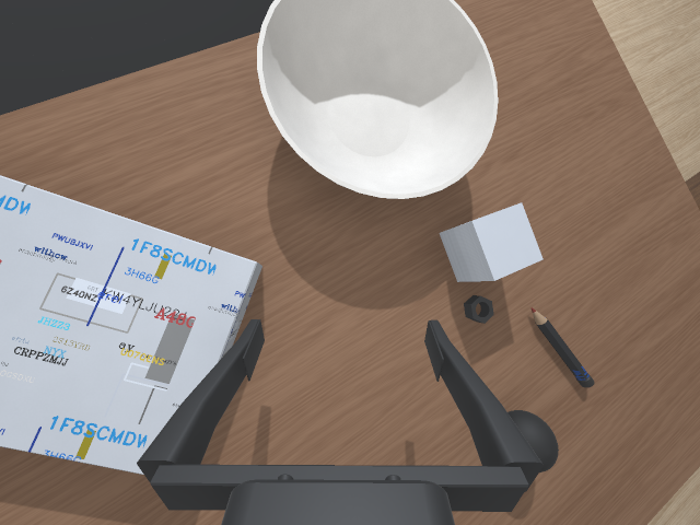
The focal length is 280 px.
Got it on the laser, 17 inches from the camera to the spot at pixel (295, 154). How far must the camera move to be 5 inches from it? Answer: 12 inches
